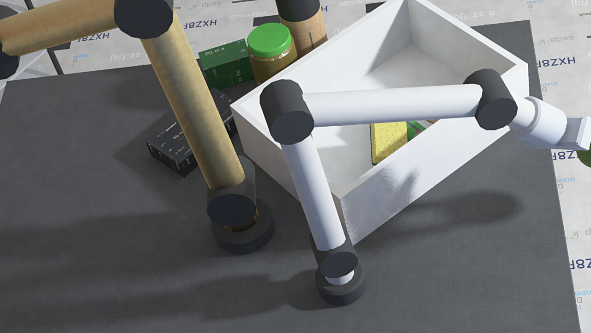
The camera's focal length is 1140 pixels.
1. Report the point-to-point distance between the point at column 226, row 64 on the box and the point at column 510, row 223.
Around 0.62 meters
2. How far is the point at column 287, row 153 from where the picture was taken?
Around 1.53 meters
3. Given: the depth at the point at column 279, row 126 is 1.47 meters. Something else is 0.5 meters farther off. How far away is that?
1.97 meters
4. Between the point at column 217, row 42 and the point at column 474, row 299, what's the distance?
Around 1.97 meters
